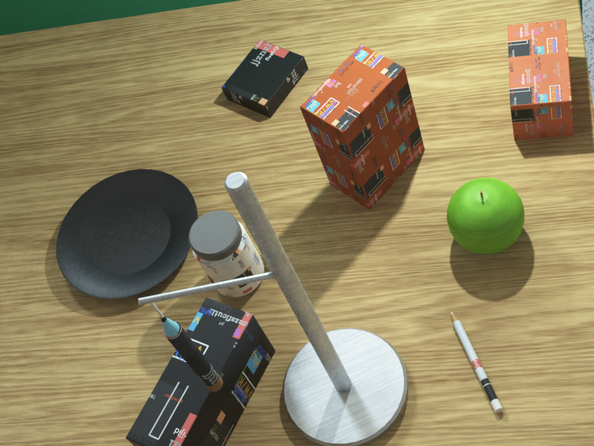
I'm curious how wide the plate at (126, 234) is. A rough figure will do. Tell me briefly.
Maybe 18 centimetres.
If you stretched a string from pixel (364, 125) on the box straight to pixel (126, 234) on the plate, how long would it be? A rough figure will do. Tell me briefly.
Around 35 centimetres, point to point.
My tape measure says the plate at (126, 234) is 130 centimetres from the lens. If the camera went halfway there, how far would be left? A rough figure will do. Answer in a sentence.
It works out to 65 centimetres.
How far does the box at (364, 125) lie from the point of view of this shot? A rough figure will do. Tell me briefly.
113 centimetres from the camera.
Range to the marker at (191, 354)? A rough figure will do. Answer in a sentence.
The camera is 94 centimetres from the marker at (191, 354).
